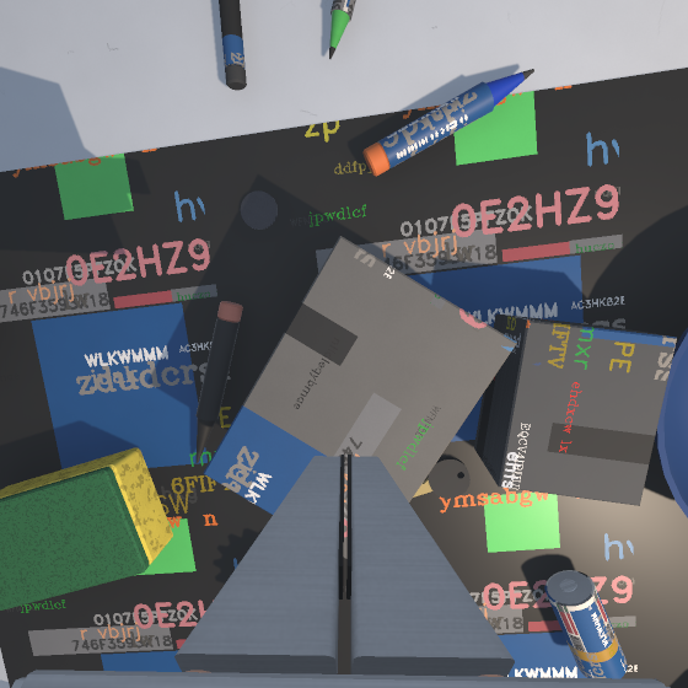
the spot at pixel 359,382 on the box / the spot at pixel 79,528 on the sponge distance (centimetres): 17.7
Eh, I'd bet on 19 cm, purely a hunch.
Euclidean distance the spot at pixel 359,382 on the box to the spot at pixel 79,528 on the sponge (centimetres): 17.7
